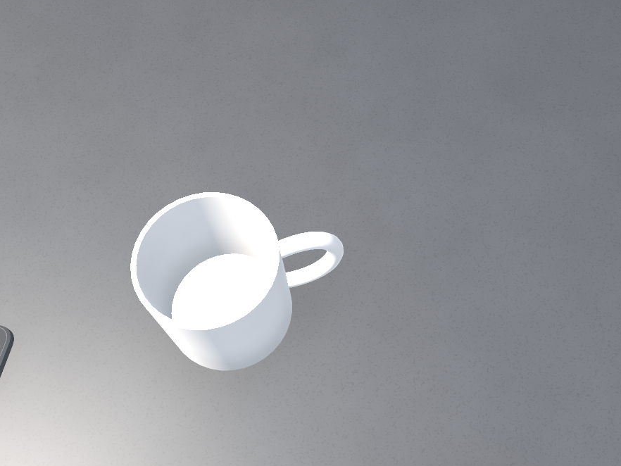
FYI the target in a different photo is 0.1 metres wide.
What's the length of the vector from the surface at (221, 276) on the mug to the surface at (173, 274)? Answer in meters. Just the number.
0.032
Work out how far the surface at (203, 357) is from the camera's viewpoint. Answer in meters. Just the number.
0.389
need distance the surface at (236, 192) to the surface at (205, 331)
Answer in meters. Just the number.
0.149
